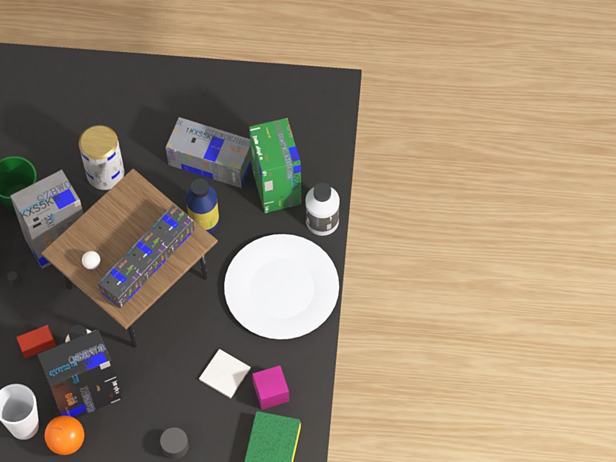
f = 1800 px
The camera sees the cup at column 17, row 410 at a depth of 294 cm.
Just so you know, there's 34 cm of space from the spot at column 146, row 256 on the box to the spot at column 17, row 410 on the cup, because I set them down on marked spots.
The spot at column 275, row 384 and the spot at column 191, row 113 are 56 cm apart.
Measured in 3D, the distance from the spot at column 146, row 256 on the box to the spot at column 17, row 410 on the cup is 34 cm.
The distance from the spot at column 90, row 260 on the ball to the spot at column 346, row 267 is 103 cm.
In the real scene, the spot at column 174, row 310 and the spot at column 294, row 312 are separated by 20 cm, point to point.
